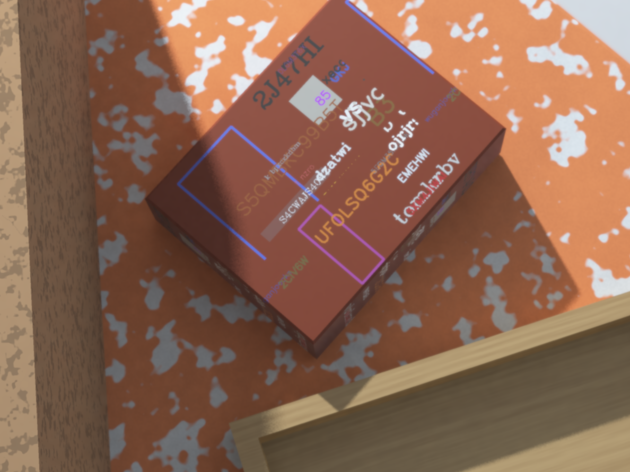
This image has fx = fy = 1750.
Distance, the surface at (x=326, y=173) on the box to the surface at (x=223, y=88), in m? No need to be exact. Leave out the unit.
0.06
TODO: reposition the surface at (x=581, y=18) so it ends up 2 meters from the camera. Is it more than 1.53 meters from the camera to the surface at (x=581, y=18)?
no
